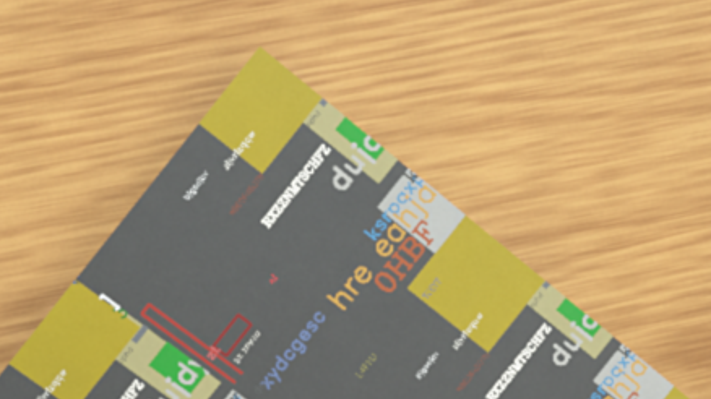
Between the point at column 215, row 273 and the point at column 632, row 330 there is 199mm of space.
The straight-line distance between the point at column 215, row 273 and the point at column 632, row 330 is 199mm.
